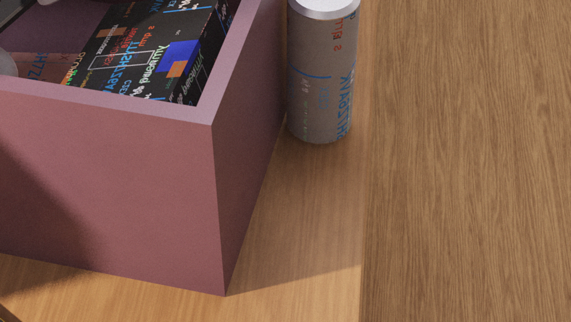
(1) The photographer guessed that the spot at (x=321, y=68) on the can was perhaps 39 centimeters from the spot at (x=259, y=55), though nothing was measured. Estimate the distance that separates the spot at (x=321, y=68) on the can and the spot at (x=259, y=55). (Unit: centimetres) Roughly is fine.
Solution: 7 centimeters
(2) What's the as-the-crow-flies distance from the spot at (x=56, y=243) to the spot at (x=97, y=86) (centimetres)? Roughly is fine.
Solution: 11 centimeters
